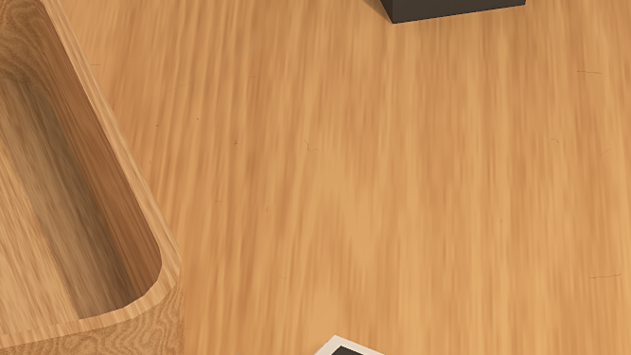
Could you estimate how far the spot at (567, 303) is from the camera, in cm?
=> 116.5 cm
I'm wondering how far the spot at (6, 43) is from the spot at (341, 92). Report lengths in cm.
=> 15.2 cm
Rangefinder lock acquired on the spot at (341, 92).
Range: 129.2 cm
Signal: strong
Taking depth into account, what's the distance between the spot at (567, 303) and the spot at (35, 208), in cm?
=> 23 cm
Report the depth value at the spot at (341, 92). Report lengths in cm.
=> 129.2 cm
